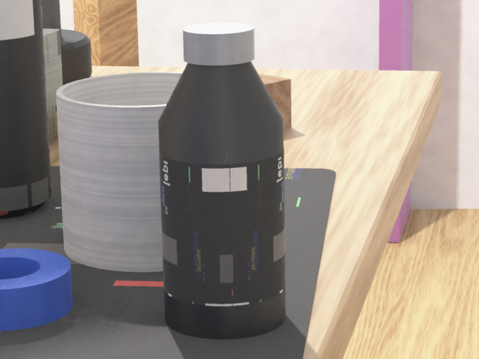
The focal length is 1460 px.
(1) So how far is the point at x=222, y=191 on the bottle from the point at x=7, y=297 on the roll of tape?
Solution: about 0.108 m
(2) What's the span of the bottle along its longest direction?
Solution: about 0.133 m
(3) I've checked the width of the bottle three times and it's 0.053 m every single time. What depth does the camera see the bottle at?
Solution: about 0.614 m
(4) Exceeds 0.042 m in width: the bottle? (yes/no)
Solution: yes
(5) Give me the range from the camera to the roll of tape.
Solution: about 0.647 m
